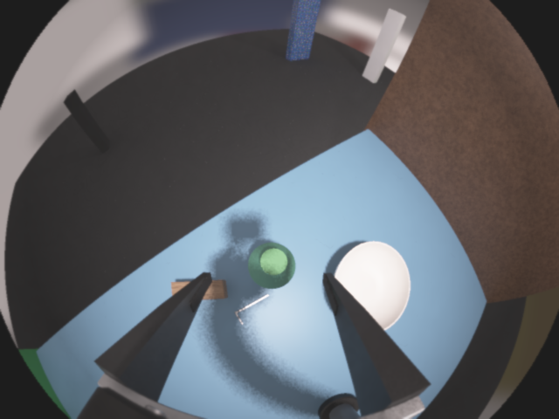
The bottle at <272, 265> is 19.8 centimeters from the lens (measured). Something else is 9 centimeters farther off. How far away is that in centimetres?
28.8

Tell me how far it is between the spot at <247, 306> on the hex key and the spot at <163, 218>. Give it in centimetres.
107.4

